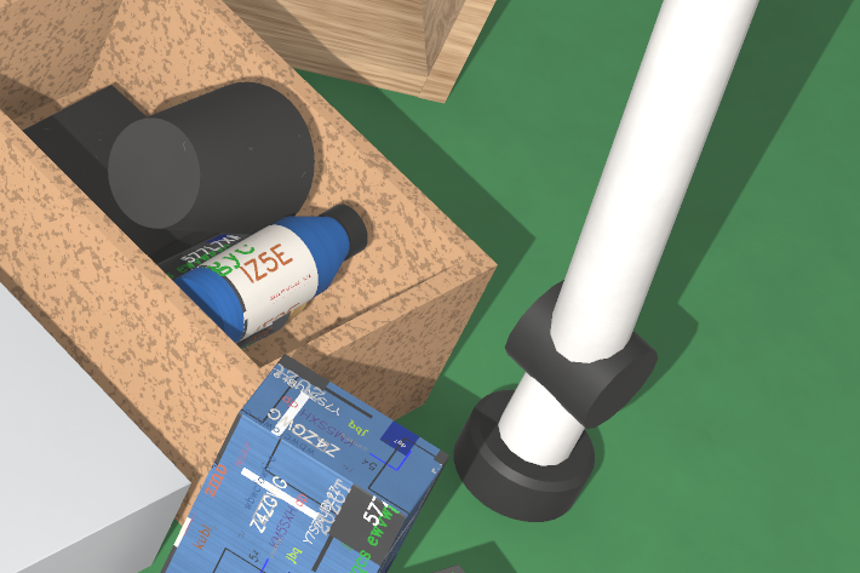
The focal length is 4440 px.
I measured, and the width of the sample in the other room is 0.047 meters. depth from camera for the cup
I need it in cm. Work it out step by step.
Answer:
Physical span ≈ 8.1 cm
Endpoints: (186, 101), (238, 233)
Span in pixels = √((238 - 186)² + (233 - 101)²) = 142 px
Distance from the camera = focal length × physical span / span in pixels = 4440 × 8.1 / 142 = 253.3 cm
